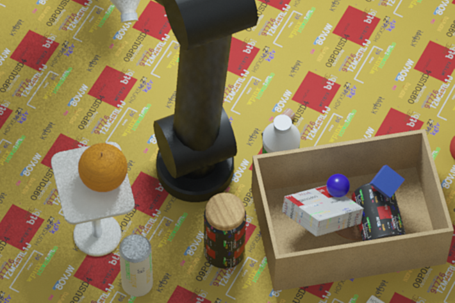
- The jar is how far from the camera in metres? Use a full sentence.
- The jar is at a depth of 3.24 meters.
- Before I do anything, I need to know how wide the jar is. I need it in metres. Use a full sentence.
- The physical width of the jar comes out to 0.07 meters.
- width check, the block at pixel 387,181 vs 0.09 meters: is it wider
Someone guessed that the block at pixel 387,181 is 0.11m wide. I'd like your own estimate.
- Nope.
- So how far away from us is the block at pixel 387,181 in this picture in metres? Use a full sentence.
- The camera sees the block at pixel 387,181 at a depth of 3.29 meters.
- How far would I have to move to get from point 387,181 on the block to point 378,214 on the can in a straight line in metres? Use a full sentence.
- A string stretched from point 387,181 on the block to point 378,214 on the can would measure 0.06 meters.
